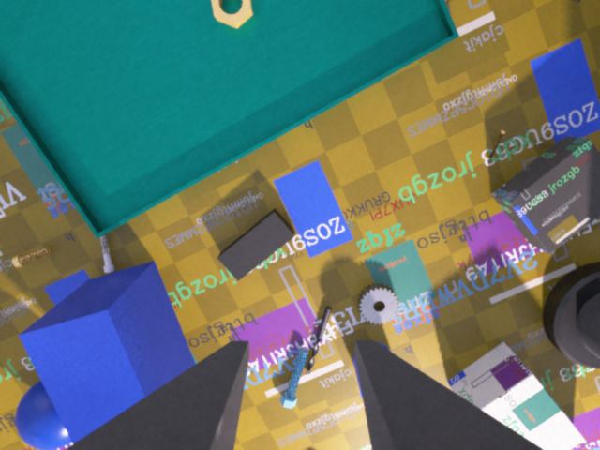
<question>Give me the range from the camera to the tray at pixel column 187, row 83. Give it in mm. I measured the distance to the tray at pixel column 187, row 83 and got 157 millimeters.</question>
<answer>From what you told me, 157 millimeters.</answer>
